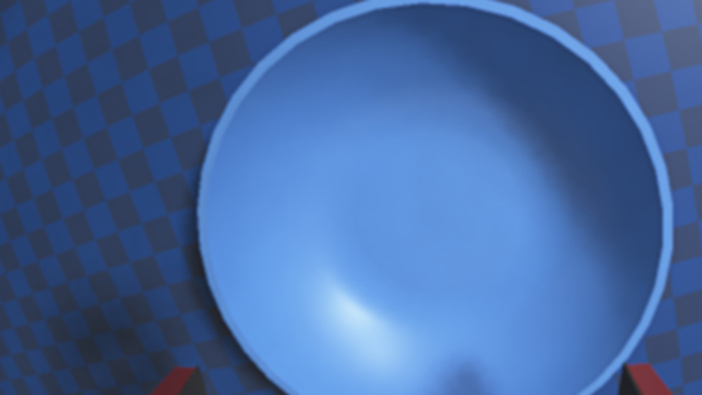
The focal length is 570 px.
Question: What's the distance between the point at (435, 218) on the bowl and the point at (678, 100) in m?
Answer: It comes to 0.095 metres.

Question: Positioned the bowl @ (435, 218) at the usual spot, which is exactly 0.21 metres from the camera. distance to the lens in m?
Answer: 0.21 metres, as you mentioned.

